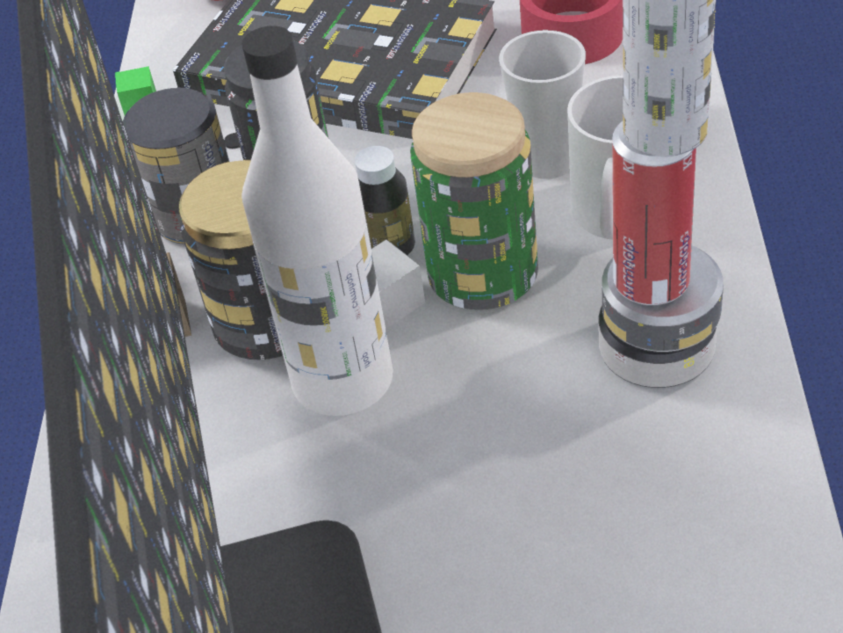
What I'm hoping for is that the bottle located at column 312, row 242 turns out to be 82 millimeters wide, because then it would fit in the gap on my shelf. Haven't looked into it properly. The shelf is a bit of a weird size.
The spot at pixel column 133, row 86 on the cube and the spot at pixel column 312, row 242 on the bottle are 448 millimeters apart.
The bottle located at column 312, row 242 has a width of 73 millimeters.
